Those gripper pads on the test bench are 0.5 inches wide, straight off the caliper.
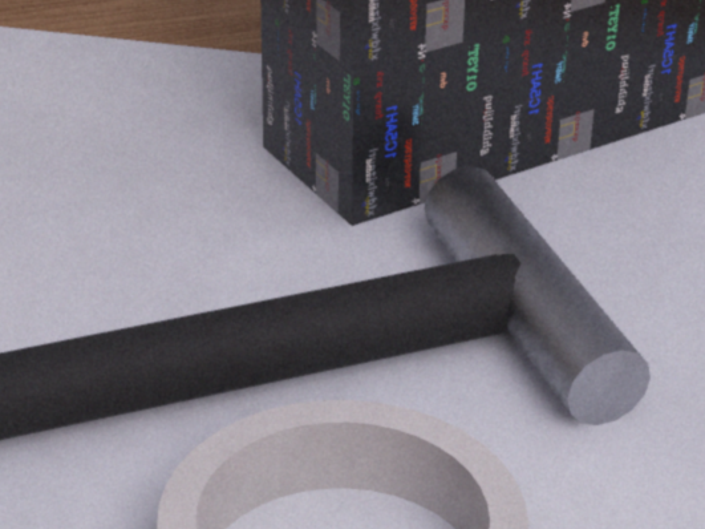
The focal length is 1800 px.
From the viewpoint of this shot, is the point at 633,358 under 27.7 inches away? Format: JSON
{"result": true}
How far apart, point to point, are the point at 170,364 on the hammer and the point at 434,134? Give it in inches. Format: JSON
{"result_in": 5.8}
